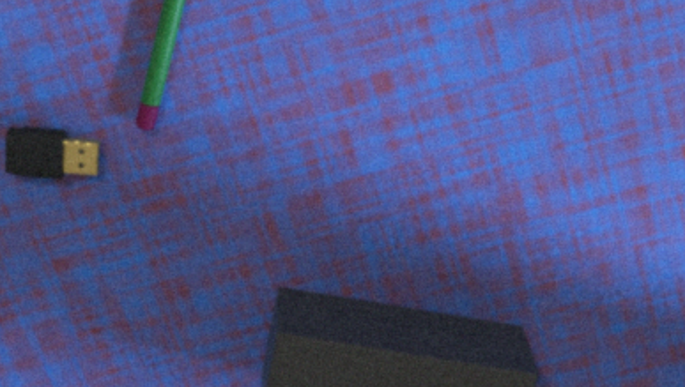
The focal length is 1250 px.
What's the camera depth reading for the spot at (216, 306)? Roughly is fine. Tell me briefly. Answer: 47 centimeters from the camera.
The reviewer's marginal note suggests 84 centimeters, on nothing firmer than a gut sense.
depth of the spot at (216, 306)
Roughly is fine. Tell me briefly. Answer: Looks like 47 centimeters.
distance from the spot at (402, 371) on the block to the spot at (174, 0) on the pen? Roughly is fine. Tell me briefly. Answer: Looks like 15 centimeters.
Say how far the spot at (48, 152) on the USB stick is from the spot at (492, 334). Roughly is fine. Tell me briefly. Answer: 17 centimeters
